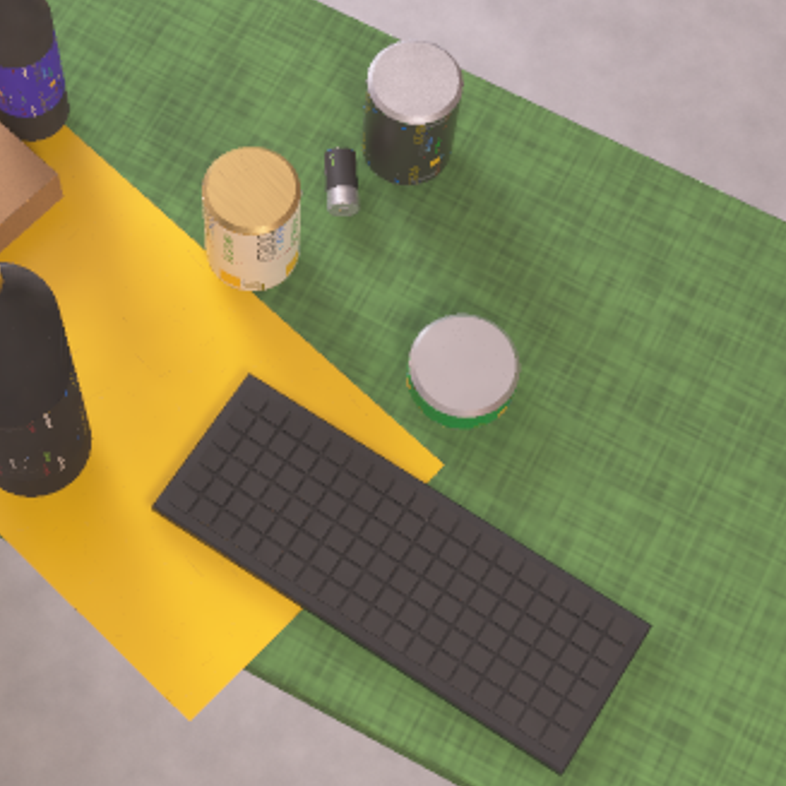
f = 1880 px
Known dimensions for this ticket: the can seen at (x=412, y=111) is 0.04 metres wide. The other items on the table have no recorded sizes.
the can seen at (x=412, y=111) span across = 0.04 metres
